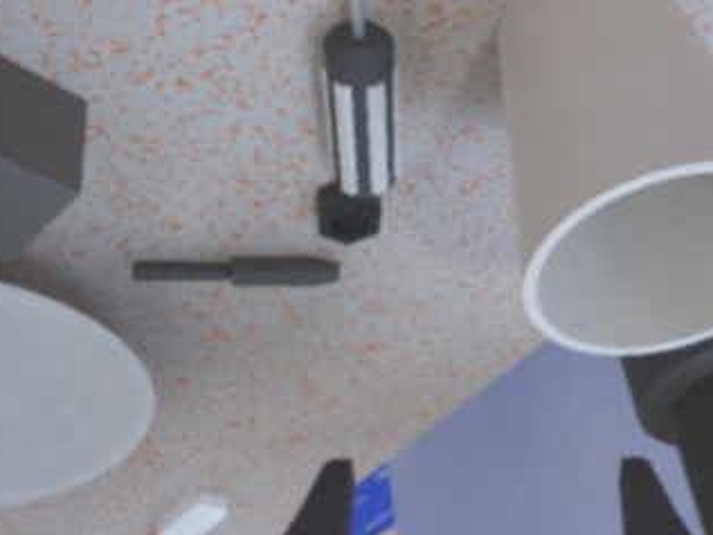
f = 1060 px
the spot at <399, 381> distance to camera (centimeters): 42.5
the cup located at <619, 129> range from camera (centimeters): 22.3
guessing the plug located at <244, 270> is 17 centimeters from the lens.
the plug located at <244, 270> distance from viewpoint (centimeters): 34.8
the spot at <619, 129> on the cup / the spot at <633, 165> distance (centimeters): 1.2
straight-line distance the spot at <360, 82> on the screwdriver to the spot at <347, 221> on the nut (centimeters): 7.3
